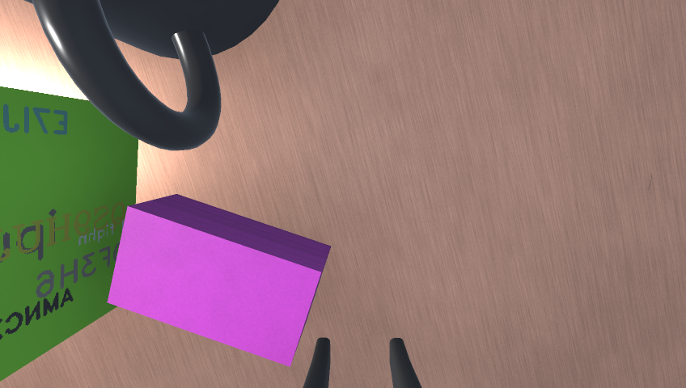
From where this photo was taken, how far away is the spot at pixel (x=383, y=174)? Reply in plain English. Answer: The camera sees the spot at pixel (x=383, y=174) at a depth of 123 mm.
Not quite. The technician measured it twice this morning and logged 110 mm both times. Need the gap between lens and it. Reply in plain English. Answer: Relative to the camera, the spot at pixel (x=383, y=174) sits at a depth of 110 mm.
